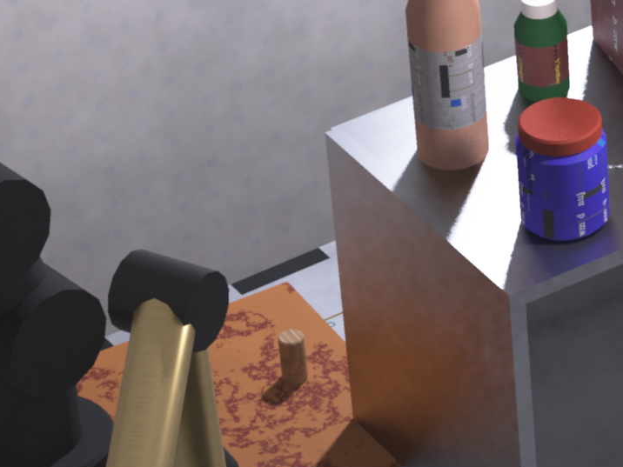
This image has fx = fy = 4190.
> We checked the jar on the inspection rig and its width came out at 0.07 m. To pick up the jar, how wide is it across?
0.07 m
